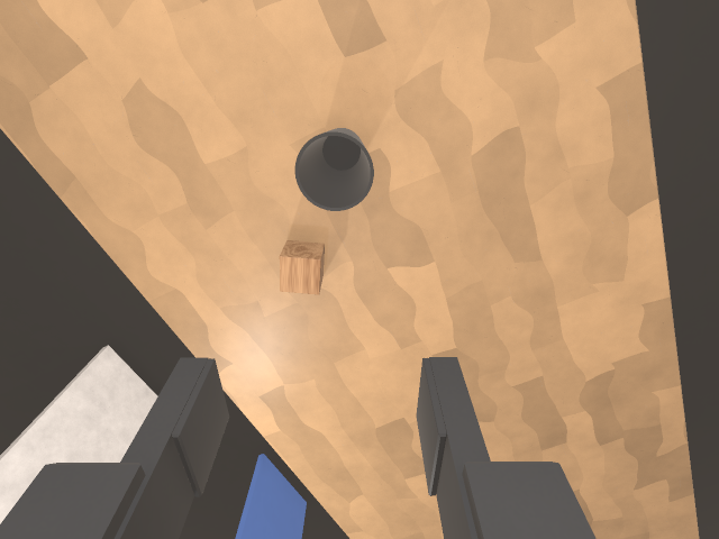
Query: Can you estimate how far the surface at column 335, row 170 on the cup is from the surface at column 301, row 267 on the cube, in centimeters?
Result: 11.4 cm.
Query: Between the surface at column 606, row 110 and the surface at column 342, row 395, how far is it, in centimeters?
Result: 49.1 cm.
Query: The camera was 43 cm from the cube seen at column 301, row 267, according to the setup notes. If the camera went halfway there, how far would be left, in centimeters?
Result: 21.5 cm.
